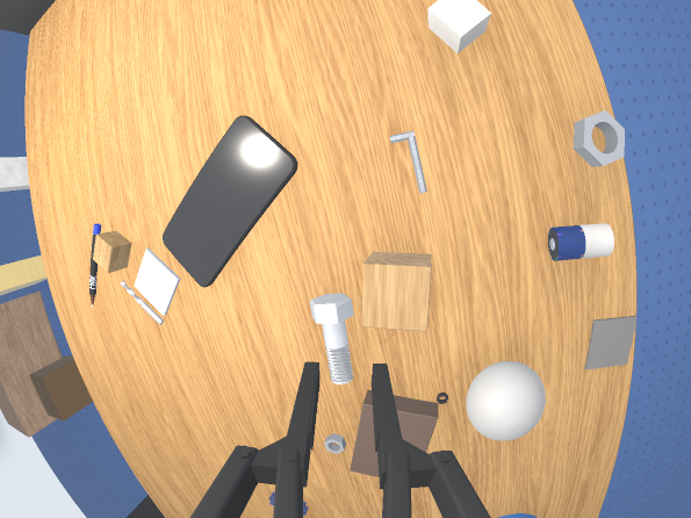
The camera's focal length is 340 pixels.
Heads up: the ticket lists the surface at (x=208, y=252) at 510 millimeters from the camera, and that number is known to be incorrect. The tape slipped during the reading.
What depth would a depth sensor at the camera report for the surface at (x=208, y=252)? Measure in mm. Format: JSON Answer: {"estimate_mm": 302}
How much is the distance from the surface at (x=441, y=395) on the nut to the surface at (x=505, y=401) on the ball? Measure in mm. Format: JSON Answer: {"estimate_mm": 77}
